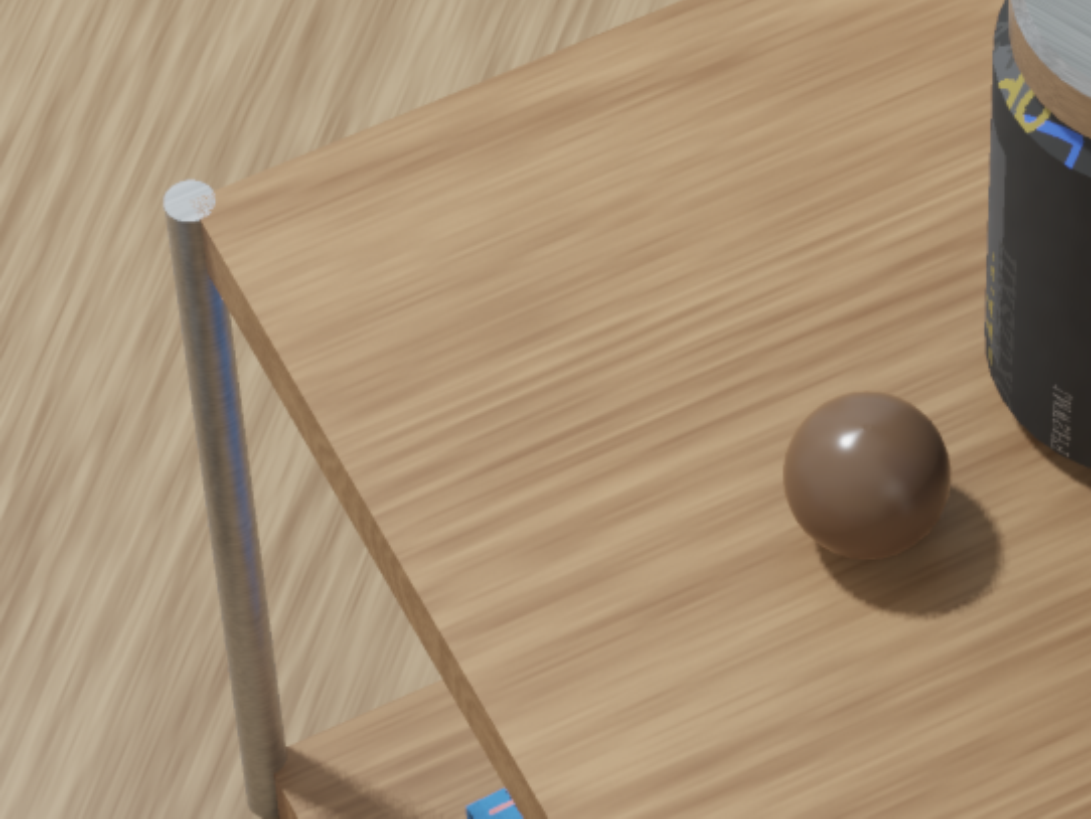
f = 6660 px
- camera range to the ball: 1.16 m
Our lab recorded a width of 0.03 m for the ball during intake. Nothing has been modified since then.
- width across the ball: 0.03 m
